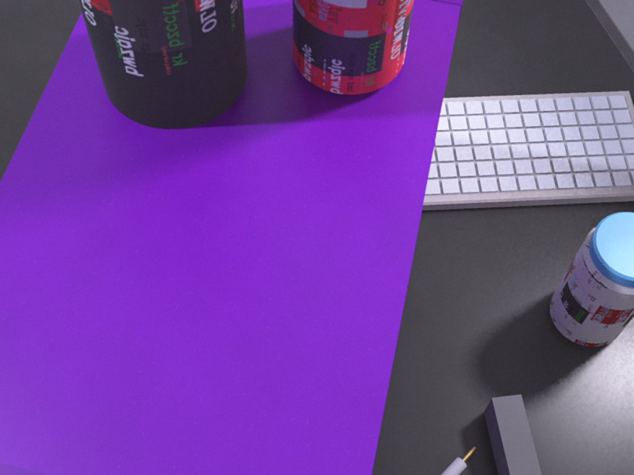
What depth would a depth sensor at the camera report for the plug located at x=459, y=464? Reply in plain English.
About 0.73 meters.
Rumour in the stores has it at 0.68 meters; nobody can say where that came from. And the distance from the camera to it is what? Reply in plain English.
Somewhere near 0.73 meters.
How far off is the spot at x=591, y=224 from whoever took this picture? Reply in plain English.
0.86 meters, roughly.
